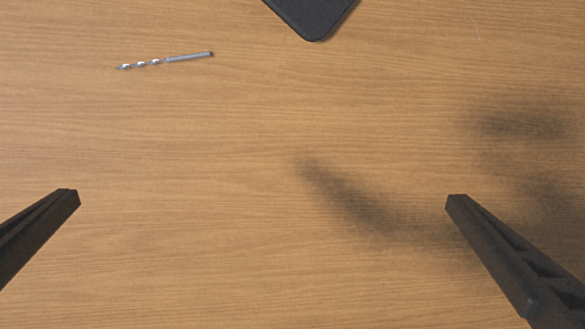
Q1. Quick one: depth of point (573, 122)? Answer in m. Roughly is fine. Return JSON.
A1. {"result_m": 0.26}

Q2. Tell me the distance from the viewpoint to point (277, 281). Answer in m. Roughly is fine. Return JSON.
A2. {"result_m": 0.24}

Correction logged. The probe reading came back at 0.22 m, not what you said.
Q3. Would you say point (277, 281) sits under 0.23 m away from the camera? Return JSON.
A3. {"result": true}

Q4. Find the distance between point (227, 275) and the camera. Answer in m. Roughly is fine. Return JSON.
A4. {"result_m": 0.21}

